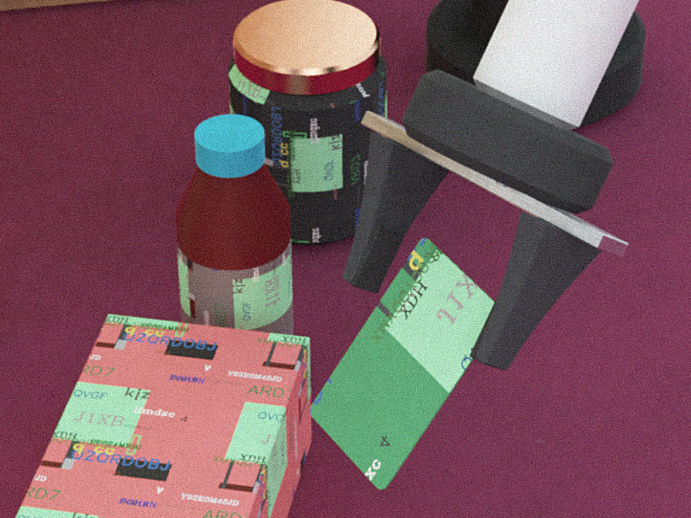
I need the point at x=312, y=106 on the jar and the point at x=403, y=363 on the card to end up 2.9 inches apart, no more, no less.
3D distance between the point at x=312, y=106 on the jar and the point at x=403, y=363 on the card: 9.7 inches.
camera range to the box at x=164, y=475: 37.3 inches.
